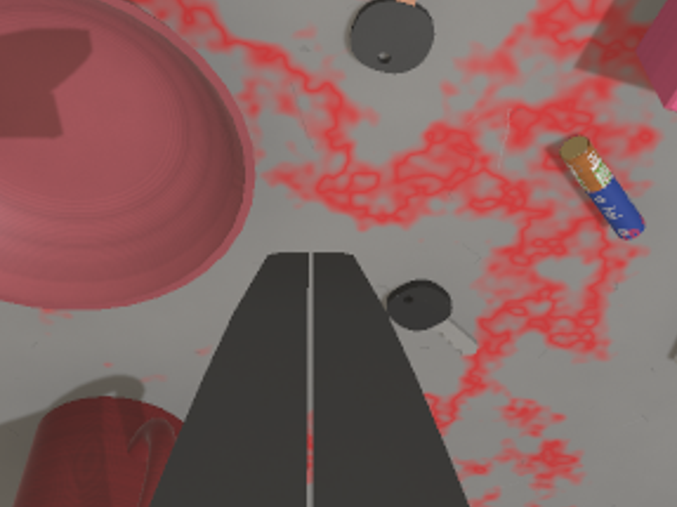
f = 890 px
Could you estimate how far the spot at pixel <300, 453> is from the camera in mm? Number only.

126

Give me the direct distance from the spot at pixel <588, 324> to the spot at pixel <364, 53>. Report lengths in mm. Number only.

155

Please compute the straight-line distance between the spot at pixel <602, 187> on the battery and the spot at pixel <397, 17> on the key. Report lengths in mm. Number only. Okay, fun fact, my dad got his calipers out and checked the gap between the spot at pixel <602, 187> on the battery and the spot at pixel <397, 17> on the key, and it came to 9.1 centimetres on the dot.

91

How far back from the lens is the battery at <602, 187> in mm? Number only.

288

